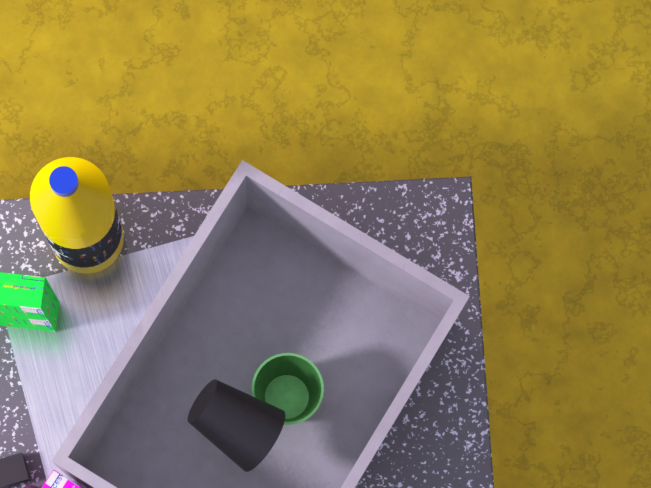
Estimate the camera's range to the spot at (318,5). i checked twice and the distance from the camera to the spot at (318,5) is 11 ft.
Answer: Based on your figure, 11 ft.
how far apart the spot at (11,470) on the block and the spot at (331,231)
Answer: I get 1.5 ft.
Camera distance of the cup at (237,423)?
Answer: The depth is 7.4 ft.
